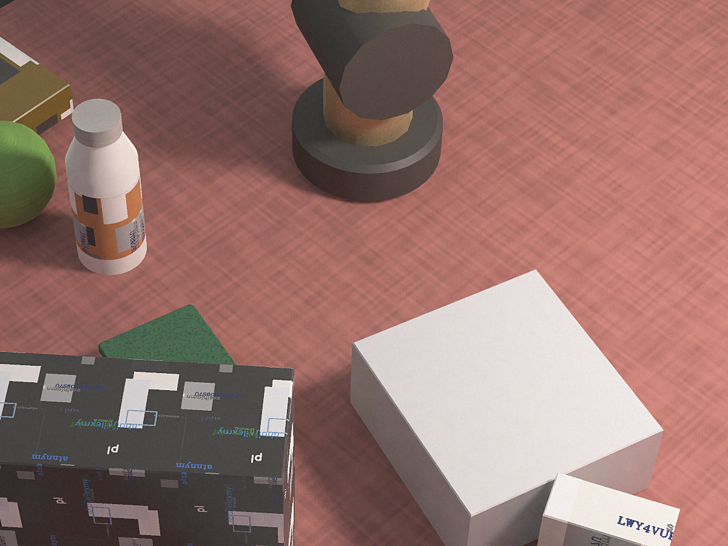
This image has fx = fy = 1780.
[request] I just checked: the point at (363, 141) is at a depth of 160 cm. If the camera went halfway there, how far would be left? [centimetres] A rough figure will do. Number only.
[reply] 80
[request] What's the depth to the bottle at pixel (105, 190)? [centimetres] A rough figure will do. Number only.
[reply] 148
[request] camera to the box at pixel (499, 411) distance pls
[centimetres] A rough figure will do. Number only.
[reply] 137
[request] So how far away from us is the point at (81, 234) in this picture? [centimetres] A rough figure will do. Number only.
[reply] 153
